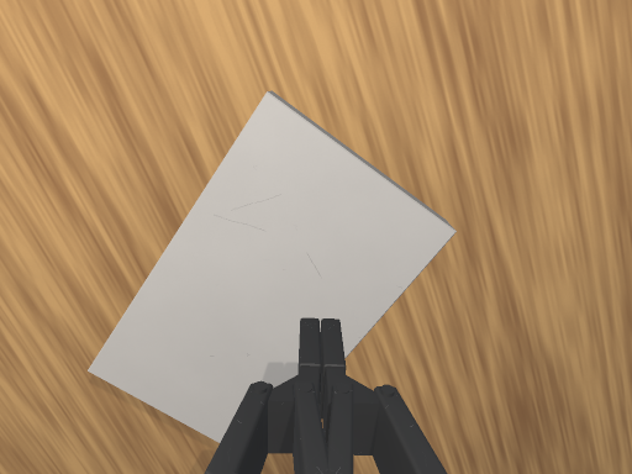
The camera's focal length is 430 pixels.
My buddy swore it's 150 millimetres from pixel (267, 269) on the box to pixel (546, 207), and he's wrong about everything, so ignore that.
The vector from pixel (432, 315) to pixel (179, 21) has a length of 226 millimetres.
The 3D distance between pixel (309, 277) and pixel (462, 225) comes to 98 millimetres.
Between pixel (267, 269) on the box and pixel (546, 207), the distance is 168 millimetres.
